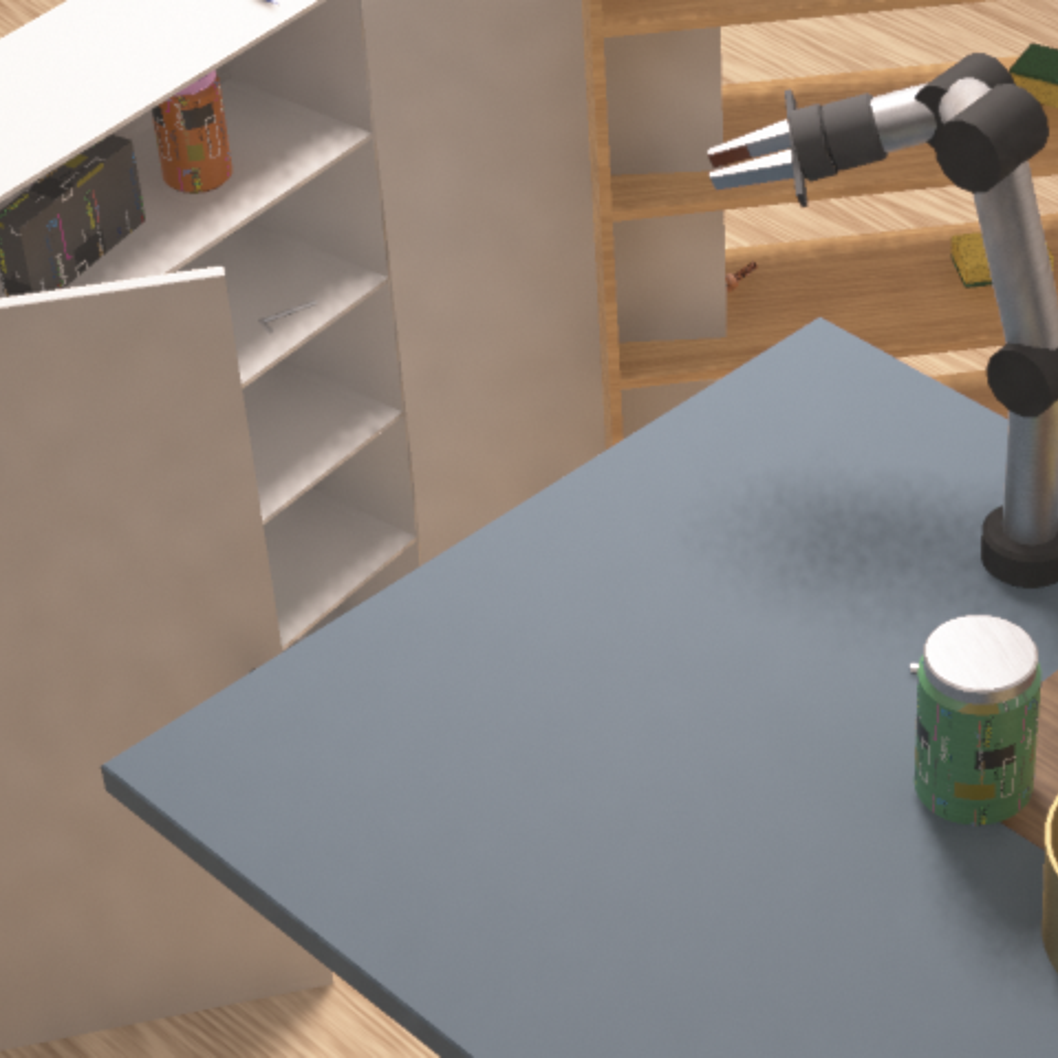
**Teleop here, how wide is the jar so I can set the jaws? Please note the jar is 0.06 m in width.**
0.06 m.

